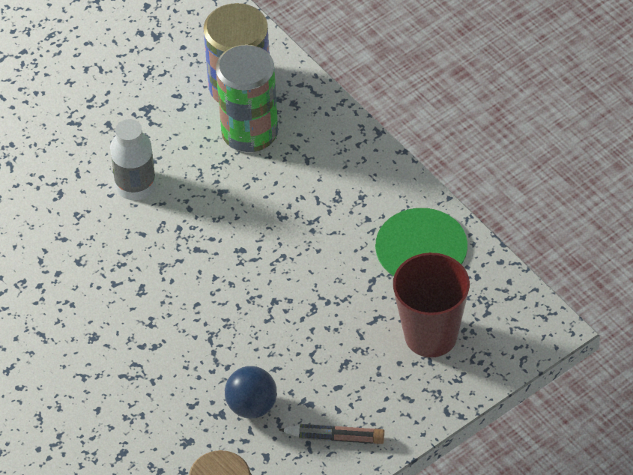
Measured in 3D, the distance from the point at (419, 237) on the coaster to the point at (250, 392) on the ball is 0.31 m.
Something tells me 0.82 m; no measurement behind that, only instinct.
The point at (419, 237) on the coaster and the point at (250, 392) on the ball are 0.31 m apart.
